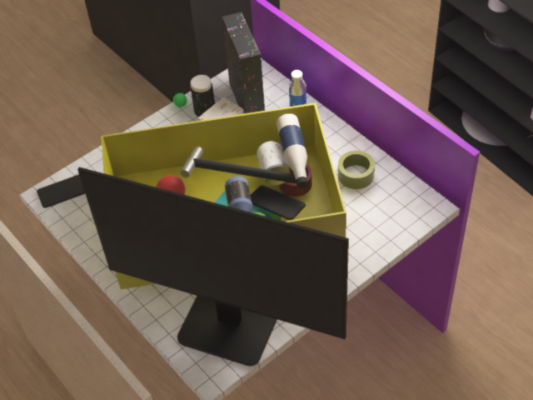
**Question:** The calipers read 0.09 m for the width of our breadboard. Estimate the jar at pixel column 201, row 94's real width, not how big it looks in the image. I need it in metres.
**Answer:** 0.07 m

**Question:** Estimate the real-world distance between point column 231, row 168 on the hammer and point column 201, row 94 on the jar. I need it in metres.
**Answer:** 0.33 m

